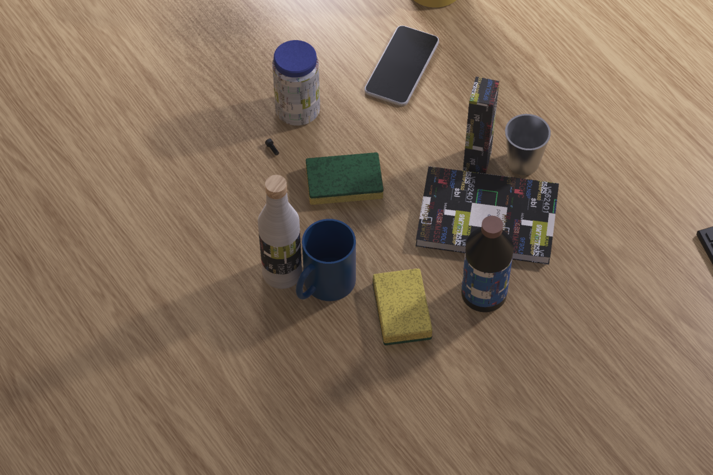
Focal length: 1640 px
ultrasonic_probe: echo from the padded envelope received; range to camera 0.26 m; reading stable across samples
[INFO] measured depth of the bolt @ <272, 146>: 2.6 m.
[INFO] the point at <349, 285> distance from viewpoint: 2.44 m.
